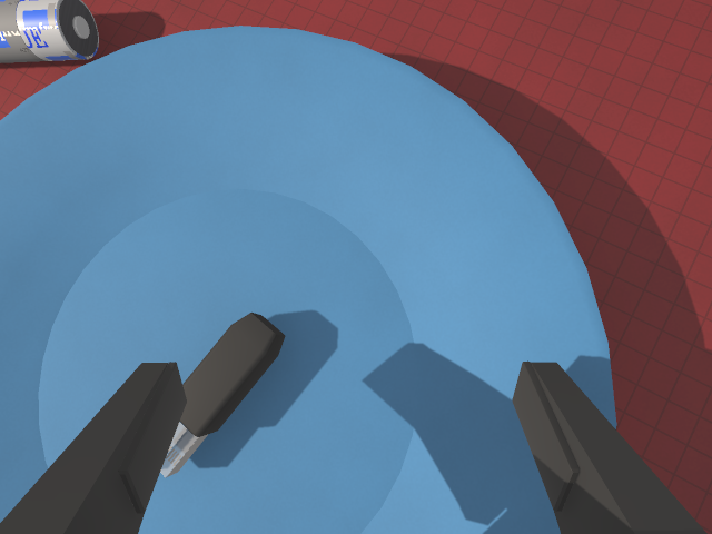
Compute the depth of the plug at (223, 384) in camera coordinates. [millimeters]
127 millimeters.
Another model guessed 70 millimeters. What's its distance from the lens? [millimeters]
127 millimeters.
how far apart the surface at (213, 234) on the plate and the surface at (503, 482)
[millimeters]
111 millimeters.
